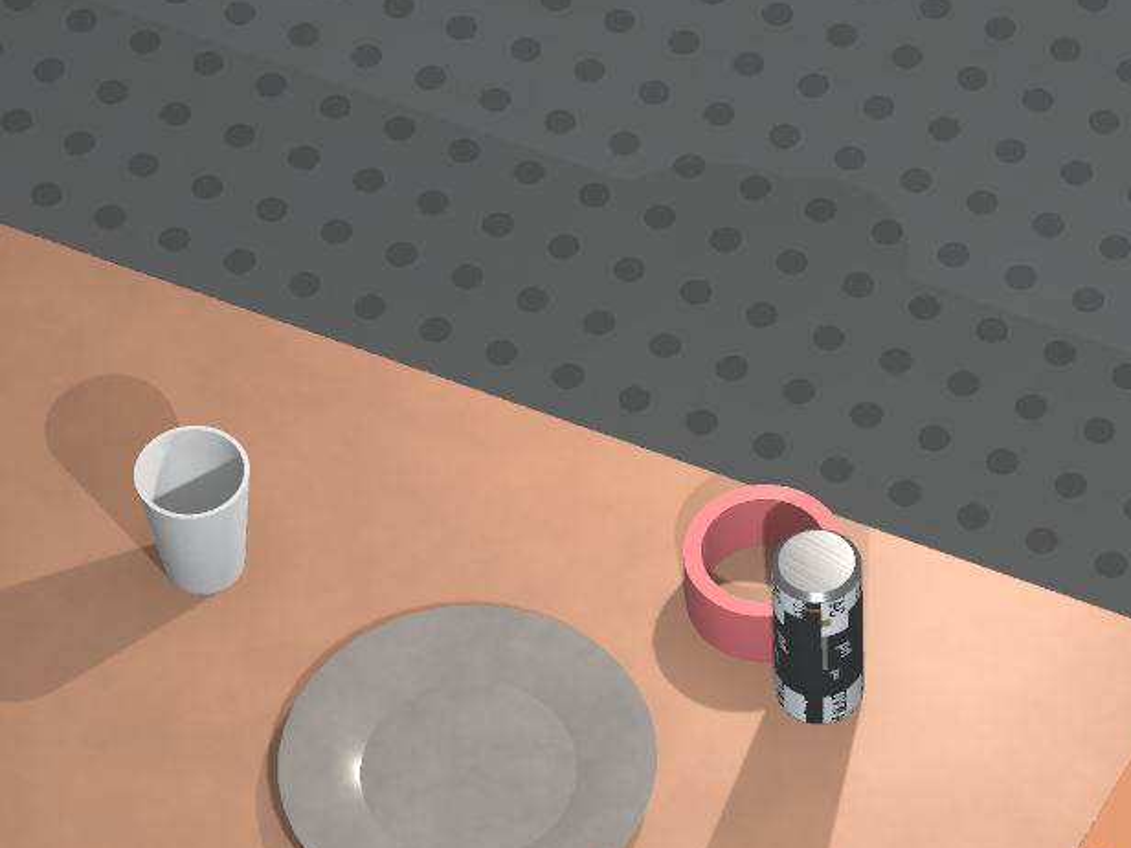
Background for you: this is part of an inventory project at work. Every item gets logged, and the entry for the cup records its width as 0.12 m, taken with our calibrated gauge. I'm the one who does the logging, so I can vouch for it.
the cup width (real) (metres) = 0.12
